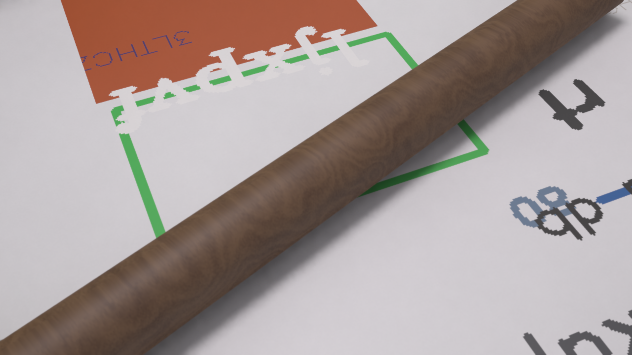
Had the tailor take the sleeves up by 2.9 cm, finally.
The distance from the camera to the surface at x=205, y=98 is 30 cm.
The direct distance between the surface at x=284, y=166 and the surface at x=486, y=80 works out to 8.3 cm.
